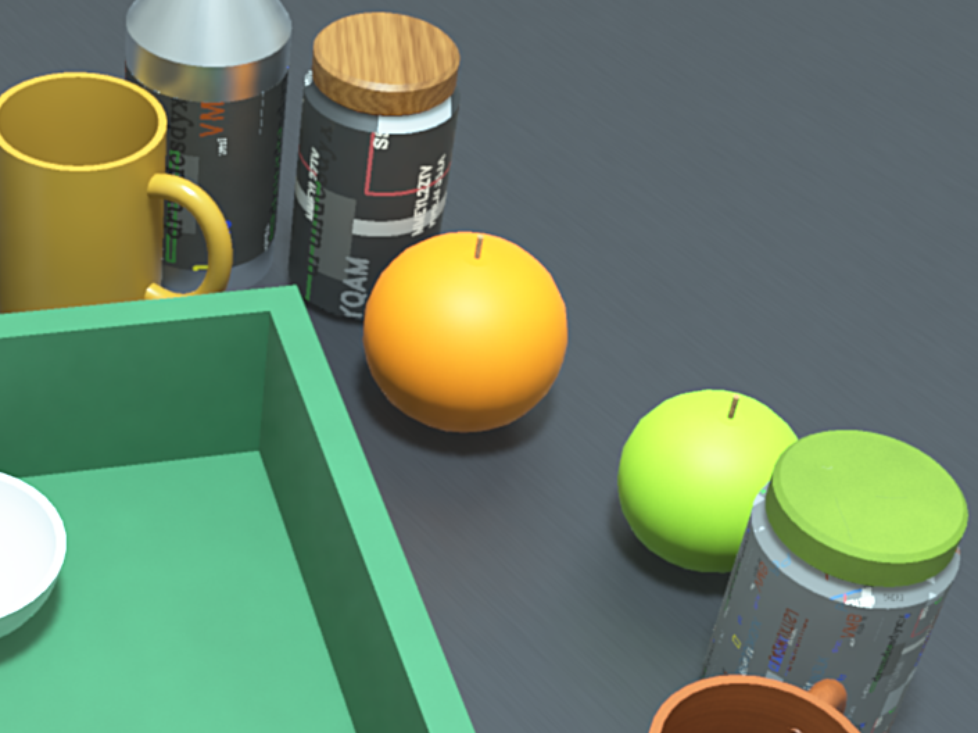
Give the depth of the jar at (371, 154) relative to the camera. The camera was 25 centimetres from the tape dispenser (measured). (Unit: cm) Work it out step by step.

Actual size: about 6.4 cm
Edge pixels: (297, 156), (449, 175)
Size in pixels = sqrt((449 - 297)^2 + (175 - 156)^2) = 153 px
Focal length: about 1990 px
Distance = focal length * actual size / size in pixels = 1990 * 6.4 / 153 = 83.2 cm
